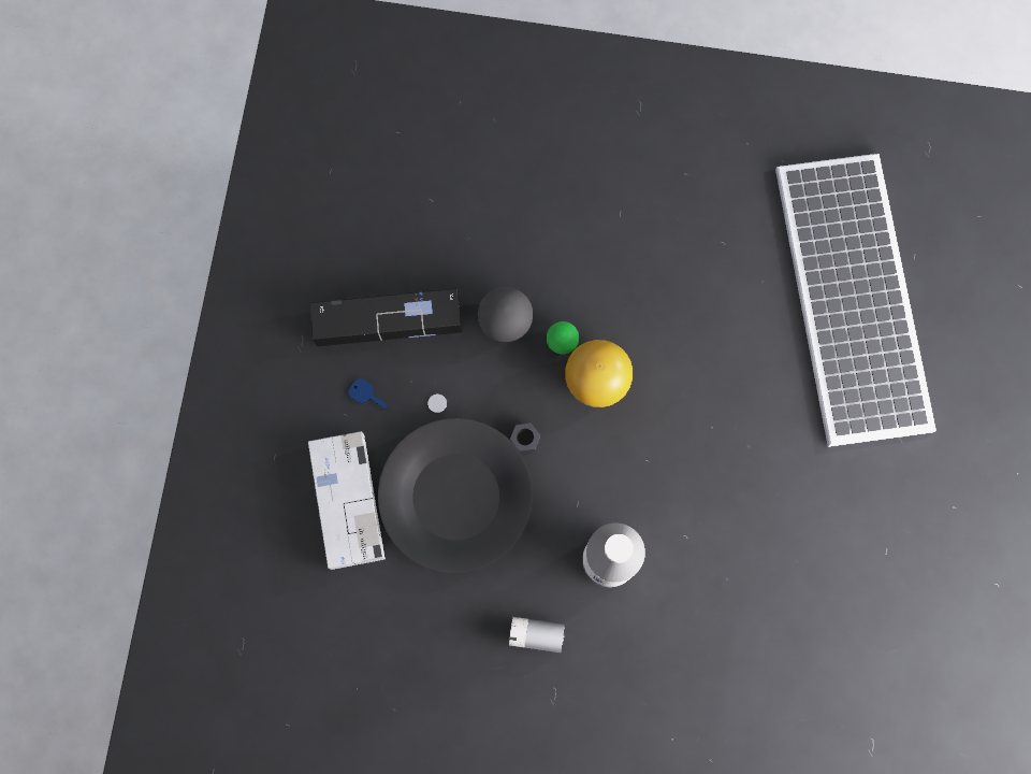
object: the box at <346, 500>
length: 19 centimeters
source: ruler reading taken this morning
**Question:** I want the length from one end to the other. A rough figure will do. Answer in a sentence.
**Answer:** The overall length of the box at <346, 500> works out to 19 centimeters.

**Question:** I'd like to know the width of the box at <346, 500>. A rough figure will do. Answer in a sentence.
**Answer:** The box at <346, 500> has a width of 8 centimeters.

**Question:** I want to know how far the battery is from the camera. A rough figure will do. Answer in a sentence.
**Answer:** The range from the camera to the battery is 188 centimeters.

